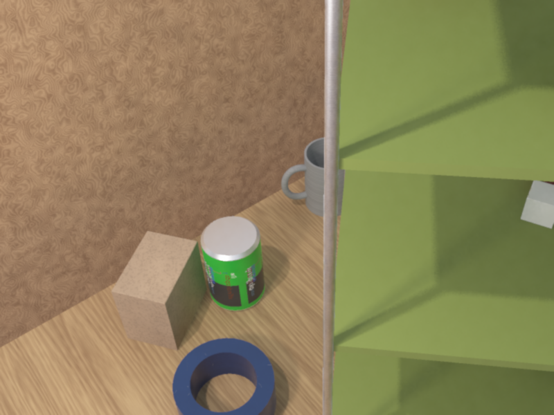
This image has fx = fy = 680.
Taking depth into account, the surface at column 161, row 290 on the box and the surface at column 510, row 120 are 48 centimetres apart.
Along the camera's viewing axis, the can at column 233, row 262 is 82 centimetres out.
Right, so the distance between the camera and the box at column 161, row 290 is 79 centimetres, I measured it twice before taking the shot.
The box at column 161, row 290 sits 79 centimetres from the camera.
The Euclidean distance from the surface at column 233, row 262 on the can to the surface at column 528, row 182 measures 34 centimetres.
